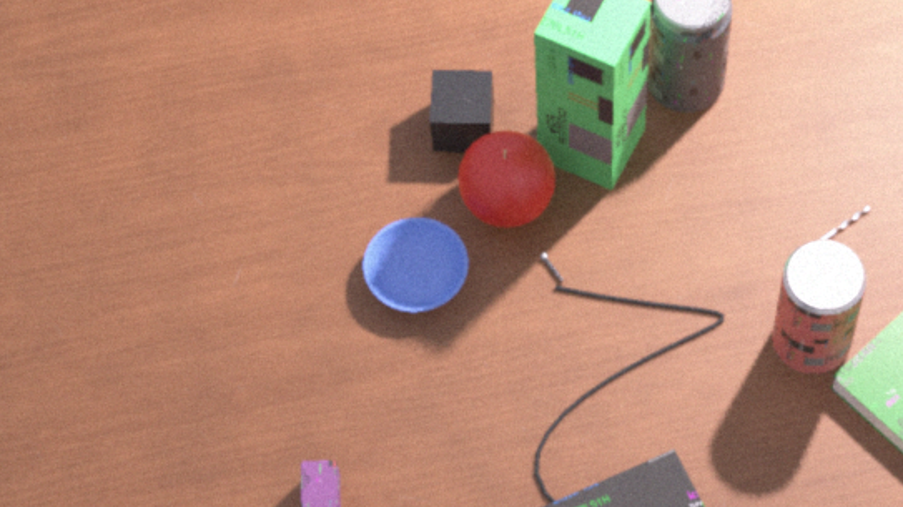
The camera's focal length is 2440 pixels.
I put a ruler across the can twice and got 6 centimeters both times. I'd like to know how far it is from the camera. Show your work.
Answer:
Real span = 6.0 cm, as given
Edge pixels: (779, 297), (858, 315)
Apparent span = √((858 - 779)² + (315 - 297)²) = 81 px
Distance from the camera = focal length × real span / apparent span = 2440 × 6.0 / 81 = 180.7 cm
